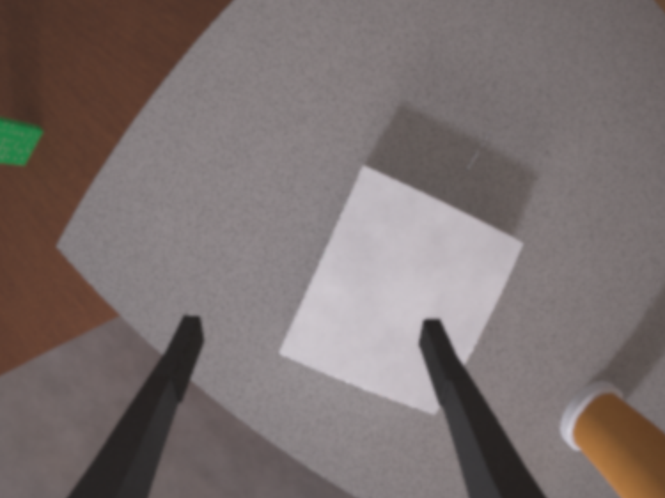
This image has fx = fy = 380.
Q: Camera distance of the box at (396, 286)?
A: 302 millimeters
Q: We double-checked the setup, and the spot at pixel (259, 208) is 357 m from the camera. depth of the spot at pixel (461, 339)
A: 307 millimeters
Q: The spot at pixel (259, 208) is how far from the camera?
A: 357 m can't be right. It looks like about 357 millimeters.
